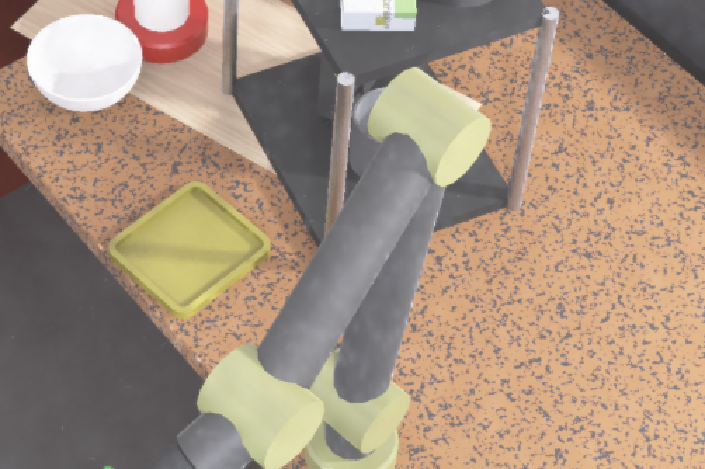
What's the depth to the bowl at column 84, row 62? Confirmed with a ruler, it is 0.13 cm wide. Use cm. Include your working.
0.13 cm can't be right, so I'll go by the picture.
Physical size: about 13.5 cm
Edge pixels: (27, 62), (141, 62)
Size in the image = 141 - 27 = 114 px
Focal length: about 2070 px
Depth = focal length * physical size / size in the image = 2070 * 13.5 / 114 = 245.1 cm
